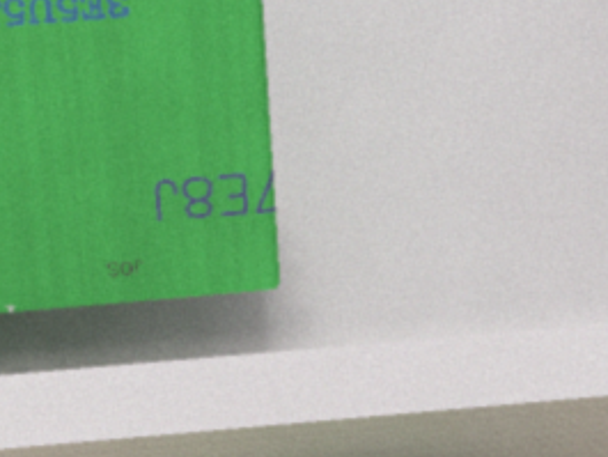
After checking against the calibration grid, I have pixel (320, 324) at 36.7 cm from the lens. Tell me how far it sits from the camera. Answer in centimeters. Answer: 36.7
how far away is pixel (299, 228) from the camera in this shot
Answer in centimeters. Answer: 37.5
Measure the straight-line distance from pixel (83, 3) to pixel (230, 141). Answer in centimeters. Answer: 2.7
